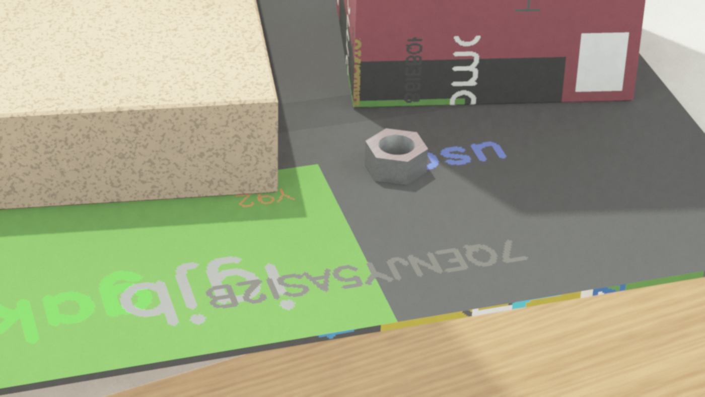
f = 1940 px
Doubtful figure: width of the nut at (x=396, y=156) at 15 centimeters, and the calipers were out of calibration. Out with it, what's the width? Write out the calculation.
Distance ≈ 56.4 cm
Edges: (365, 153), (427, 160)
Size in pixels = √((427 - 365)² + (160 - 153)²) = 62 px
Physical size = distance × size in pixels / focal length = 56.4 × 62 / 1940 = 1.8 cm
